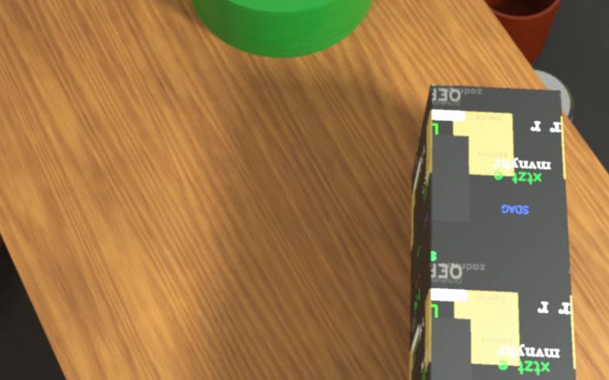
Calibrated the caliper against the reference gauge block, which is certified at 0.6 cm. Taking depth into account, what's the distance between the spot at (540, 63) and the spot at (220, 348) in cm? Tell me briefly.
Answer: About 56.4 cm.
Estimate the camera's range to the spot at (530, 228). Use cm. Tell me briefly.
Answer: Somewhere near 49.2 cm.
